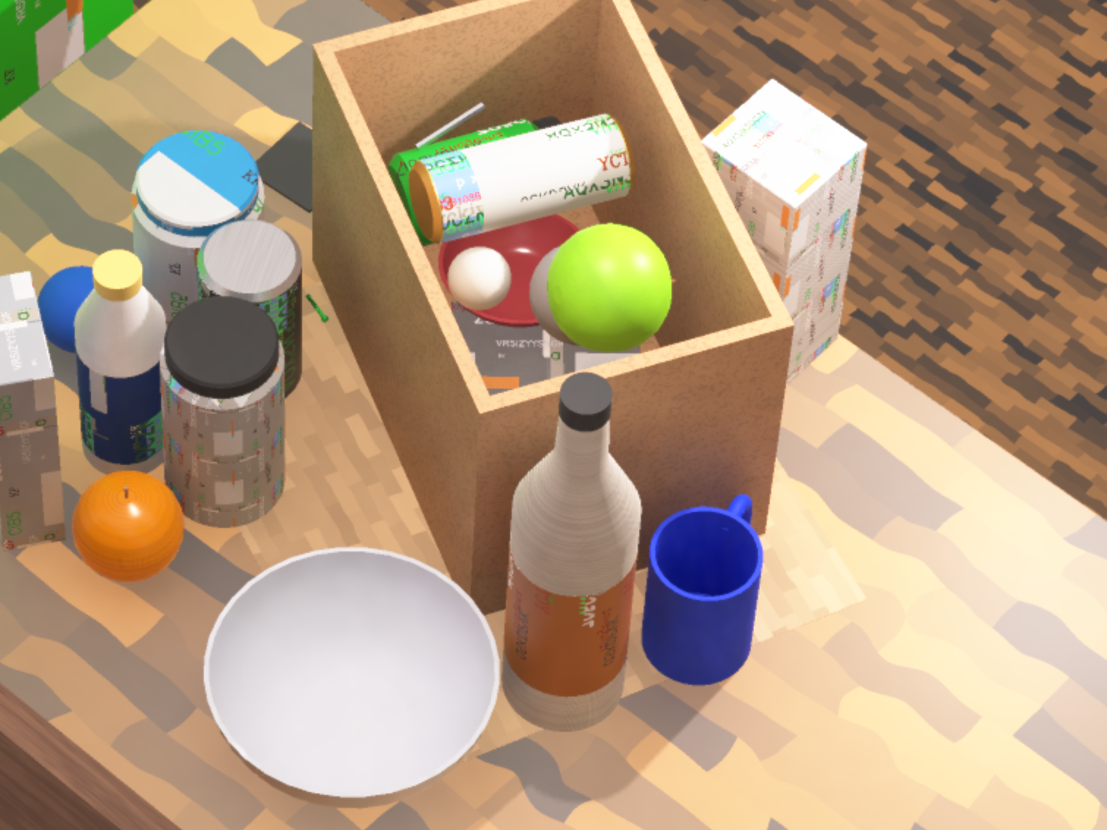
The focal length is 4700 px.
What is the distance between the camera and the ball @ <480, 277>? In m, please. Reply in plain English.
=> Roughly 2.93 meters.
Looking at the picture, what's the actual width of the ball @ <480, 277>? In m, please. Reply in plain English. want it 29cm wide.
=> Close to 0.04 meters.
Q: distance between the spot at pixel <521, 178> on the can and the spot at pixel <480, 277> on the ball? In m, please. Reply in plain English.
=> My estimate is 0.07 meters.
